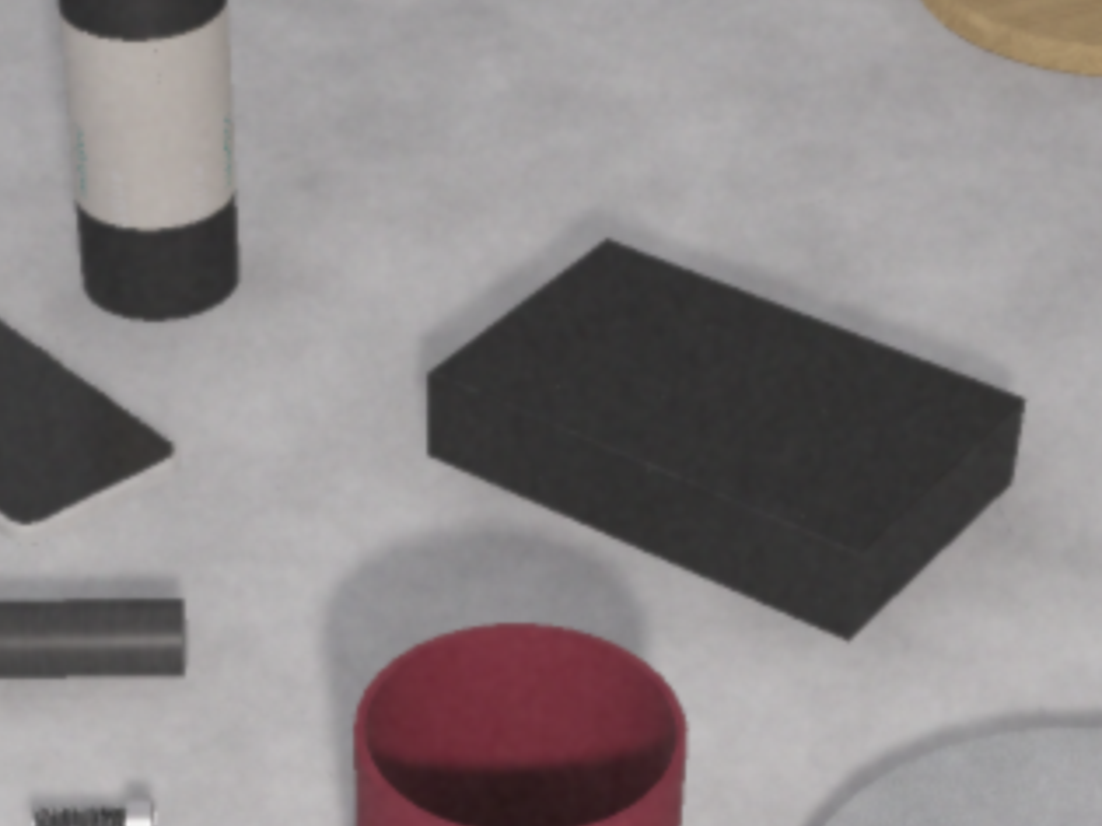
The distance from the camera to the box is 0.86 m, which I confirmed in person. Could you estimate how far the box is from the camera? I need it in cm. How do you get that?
Depth = 86.0 cm, as given
Answer: 86.0 cm
